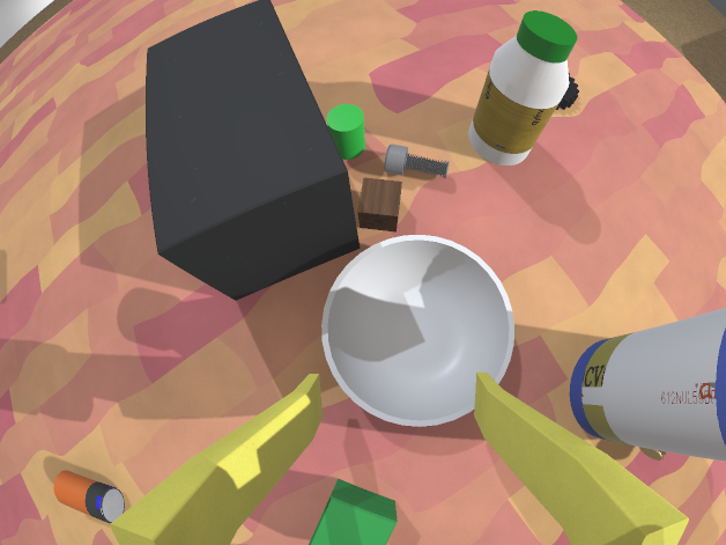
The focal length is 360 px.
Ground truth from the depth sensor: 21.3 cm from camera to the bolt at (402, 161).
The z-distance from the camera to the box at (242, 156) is 13.7 cm.
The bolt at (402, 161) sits 21.3 cm from the camera.
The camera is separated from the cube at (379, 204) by 19.9 cm.
